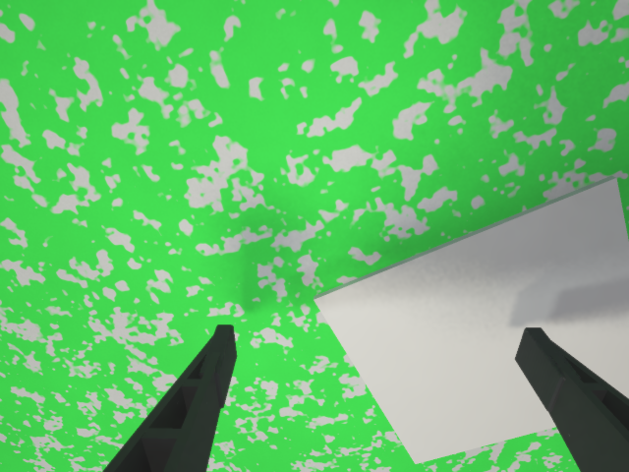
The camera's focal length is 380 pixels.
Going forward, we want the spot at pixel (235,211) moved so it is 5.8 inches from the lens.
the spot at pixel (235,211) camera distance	5 inches
